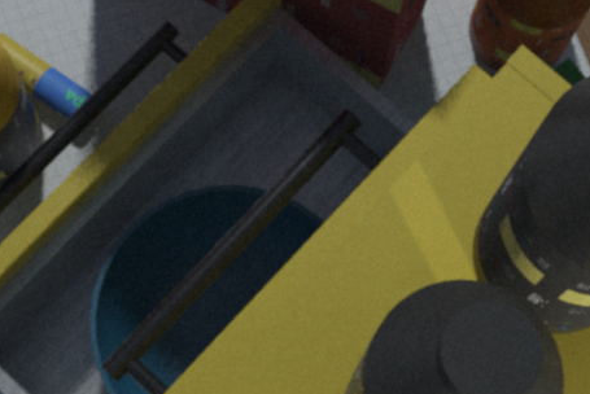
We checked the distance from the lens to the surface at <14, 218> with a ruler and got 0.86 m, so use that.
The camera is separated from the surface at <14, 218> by 0.86 m.
